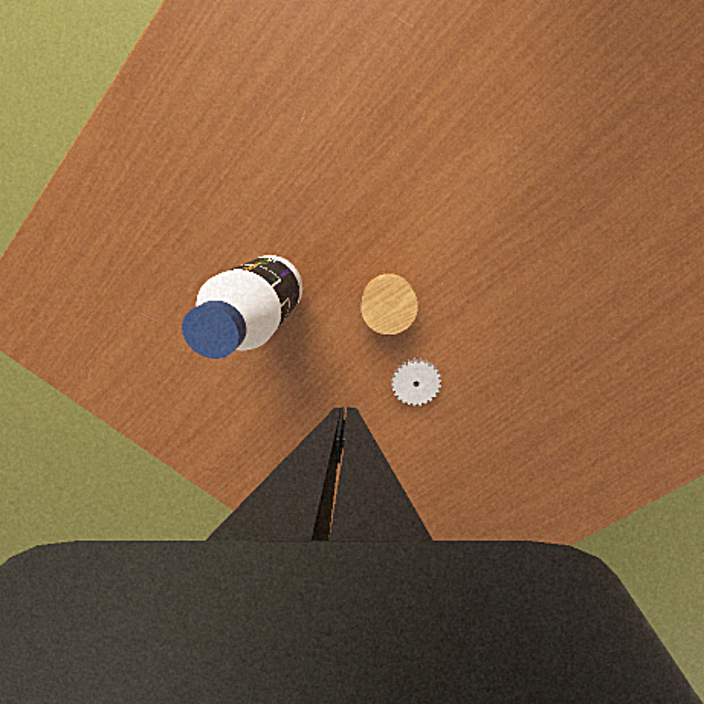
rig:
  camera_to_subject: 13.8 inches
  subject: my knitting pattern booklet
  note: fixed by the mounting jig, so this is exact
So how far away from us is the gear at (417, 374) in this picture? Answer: about 13.2 inches
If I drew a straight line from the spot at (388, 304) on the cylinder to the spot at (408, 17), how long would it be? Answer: about 7.5 inches
